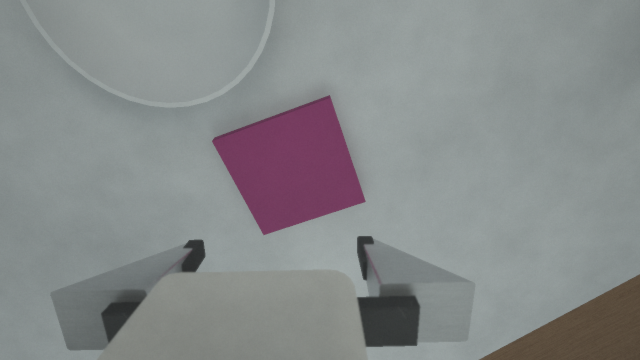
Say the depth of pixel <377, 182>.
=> 279 mm, roughly.
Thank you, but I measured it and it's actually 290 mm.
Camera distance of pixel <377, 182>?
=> That's 290 mm.
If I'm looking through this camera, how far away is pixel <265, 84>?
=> Depth: 245 mm.
